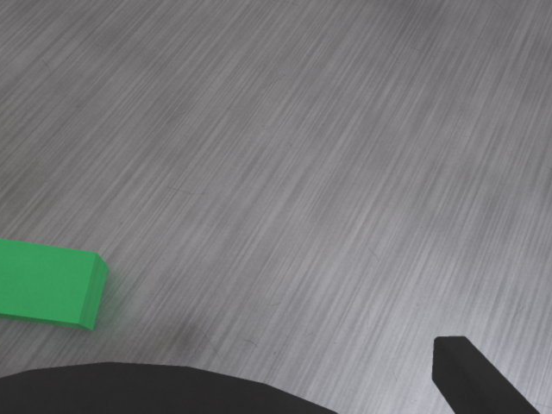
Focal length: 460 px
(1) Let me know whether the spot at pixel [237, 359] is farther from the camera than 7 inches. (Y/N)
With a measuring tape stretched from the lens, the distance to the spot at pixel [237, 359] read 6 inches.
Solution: N
